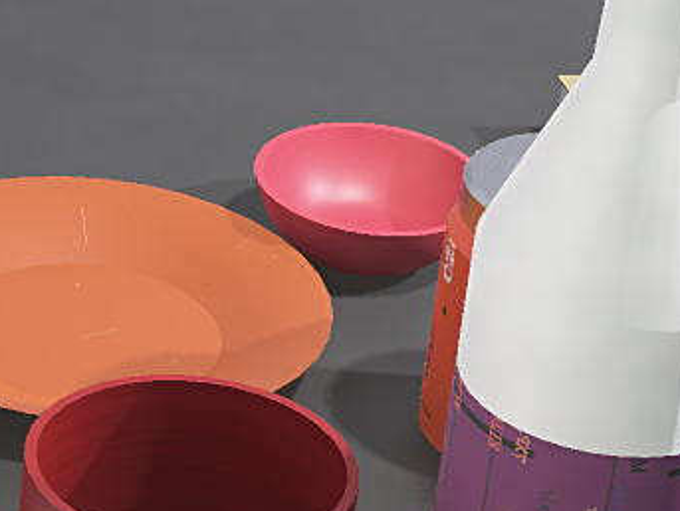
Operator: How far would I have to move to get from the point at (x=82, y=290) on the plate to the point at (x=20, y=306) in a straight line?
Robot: Approximately 2.4 cm.
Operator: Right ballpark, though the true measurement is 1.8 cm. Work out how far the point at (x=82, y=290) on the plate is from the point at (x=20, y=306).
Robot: Straight line: 1.8 cm.
